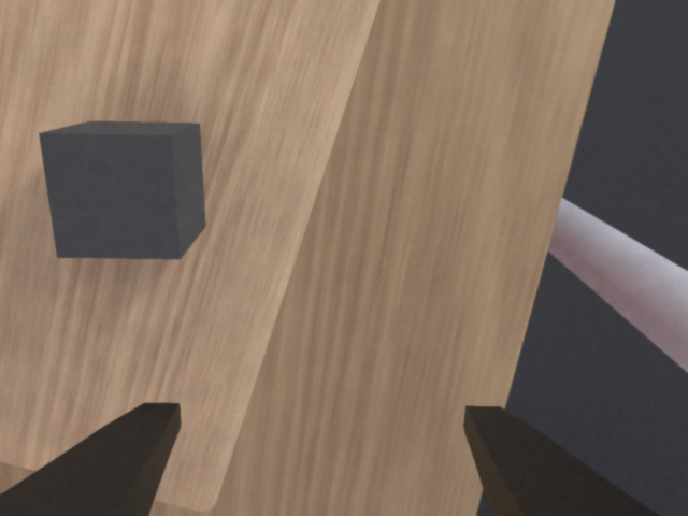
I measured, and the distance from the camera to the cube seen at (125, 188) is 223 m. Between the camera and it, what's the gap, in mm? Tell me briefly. Roughly 223 millimeters. The 223 m figure must have the wrong number or unit.
